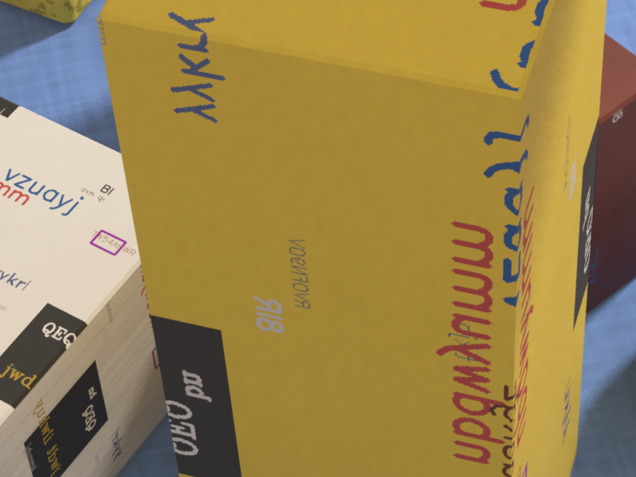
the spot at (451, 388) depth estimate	423 millimeters
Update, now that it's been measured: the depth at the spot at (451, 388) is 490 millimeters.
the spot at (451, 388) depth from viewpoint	490 millimeters
